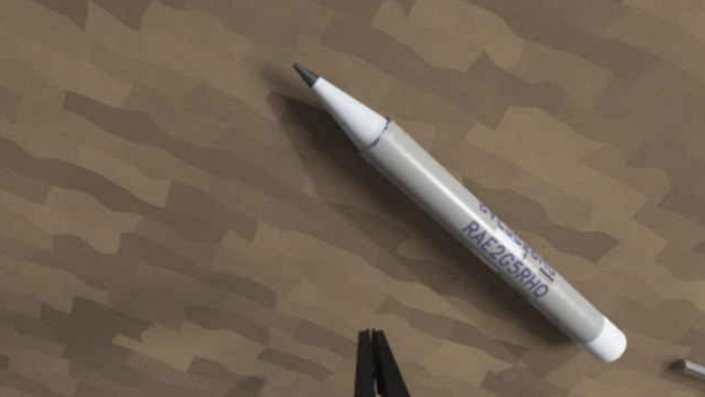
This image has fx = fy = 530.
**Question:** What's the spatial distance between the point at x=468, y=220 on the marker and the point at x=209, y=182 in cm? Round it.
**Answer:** Going straight from the point at x=468, y=220 on the marker to the point at x=209, y=182 covers 8 cm.

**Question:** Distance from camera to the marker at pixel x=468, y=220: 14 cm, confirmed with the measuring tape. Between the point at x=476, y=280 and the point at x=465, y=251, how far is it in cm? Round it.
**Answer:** The 3D distance between the point at x=465, y=251 and the point at x=476, y=280 comes to 1 cm.

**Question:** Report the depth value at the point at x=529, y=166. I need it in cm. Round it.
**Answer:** The depth at the point at x=529, y=166 is 14 cm.

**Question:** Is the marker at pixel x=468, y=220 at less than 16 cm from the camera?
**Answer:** Yes

